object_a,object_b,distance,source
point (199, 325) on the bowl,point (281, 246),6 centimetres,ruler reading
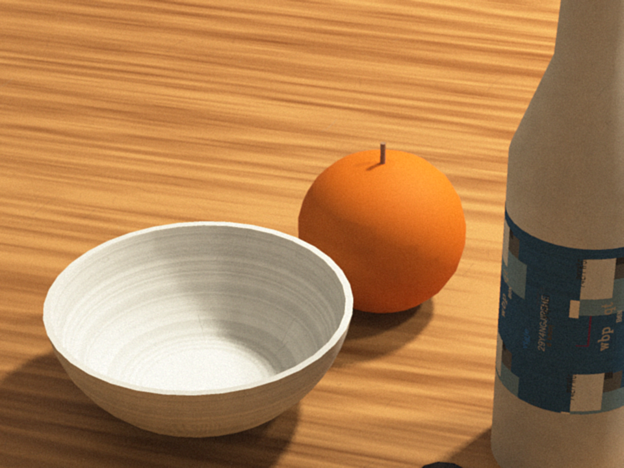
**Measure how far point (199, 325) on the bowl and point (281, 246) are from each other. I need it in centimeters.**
6 centimetres, going by the figure you gave.

